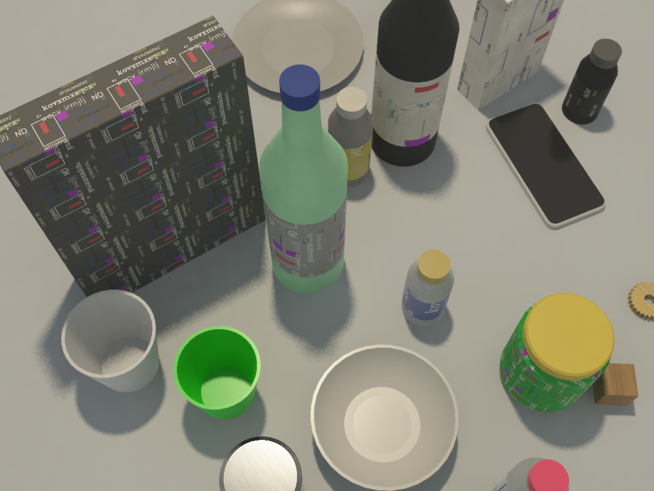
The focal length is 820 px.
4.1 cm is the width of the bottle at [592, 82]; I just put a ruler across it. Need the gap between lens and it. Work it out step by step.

True size ≈ 4.1 cm (as stated)
Edge pixels: (575, 73), (610, 89)
Size in pixels = √((610 - 575)² + (89 - 73)²) = 38 px
Distance from the camera = focal length × true size / size in pixels = 820 × 4.1 / 38 = 88.5 cm
